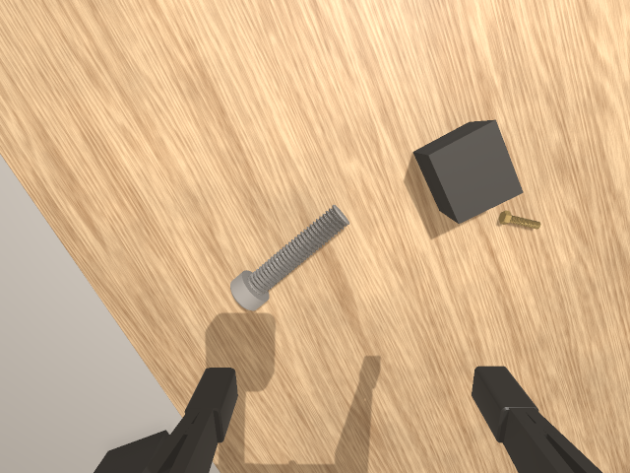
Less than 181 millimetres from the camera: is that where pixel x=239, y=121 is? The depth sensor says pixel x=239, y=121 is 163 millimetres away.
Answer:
yep
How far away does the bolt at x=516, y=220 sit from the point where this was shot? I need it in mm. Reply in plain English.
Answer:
169 millimetres.
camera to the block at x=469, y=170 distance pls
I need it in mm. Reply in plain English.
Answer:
142 millimetres.
